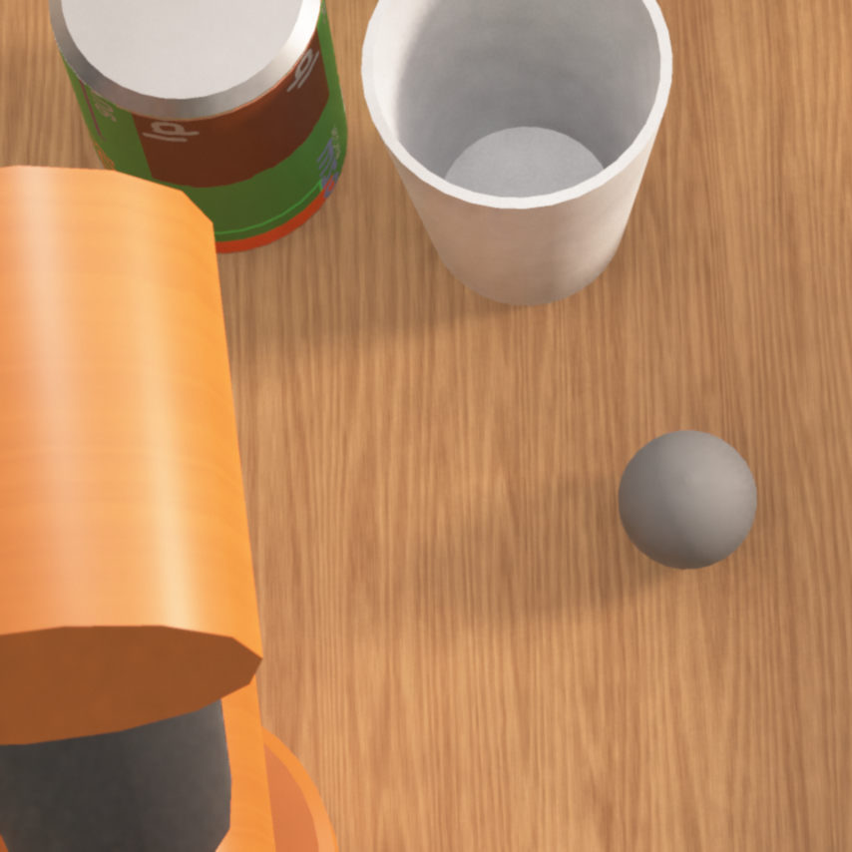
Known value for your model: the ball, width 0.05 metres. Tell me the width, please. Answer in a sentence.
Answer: The width of the ball is 0.05 metres.
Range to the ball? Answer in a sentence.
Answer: The ball is at a depth of 1.3 metres.
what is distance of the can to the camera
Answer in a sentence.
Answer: The camera sees the can at a depth of 1.25 metres.
